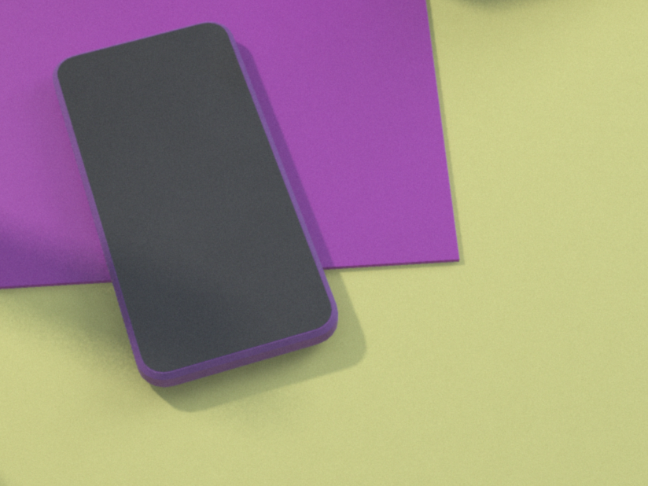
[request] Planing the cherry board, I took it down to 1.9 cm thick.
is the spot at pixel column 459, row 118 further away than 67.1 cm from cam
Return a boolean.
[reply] False
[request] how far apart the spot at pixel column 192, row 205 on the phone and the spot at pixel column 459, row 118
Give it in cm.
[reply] 10.4 cm.
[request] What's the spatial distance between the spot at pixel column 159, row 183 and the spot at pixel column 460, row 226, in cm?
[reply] 10.5 cm.
